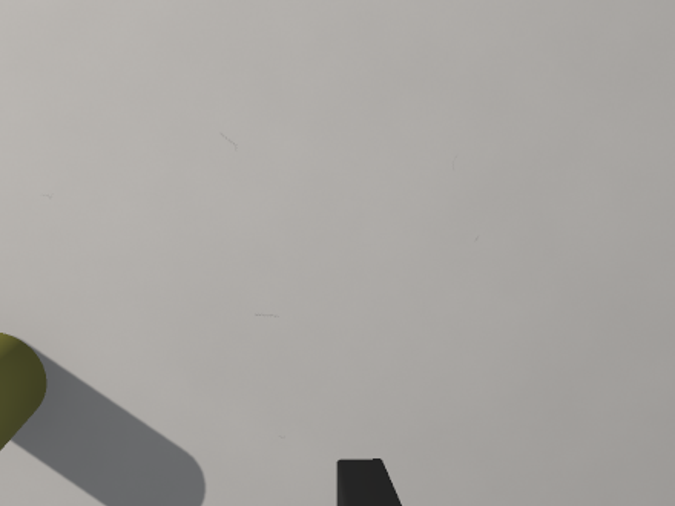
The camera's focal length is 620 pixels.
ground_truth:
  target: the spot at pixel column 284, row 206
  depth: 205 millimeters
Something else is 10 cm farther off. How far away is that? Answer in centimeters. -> 30.5 cm
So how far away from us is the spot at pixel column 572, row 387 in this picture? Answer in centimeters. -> approximately 22.6 cm
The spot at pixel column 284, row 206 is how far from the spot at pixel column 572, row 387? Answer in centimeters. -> approximately 12.2 cm
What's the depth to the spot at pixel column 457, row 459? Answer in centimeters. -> approximately 22.8 cm
